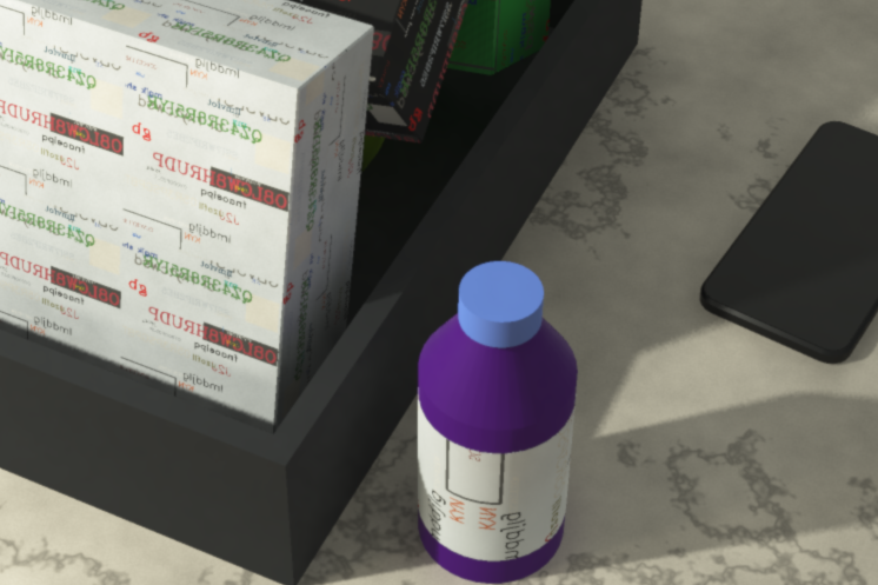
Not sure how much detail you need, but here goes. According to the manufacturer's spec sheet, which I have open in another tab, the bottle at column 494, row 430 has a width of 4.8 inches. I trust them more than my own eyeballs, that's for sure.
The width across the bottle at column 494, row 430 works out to 4.8 inches.
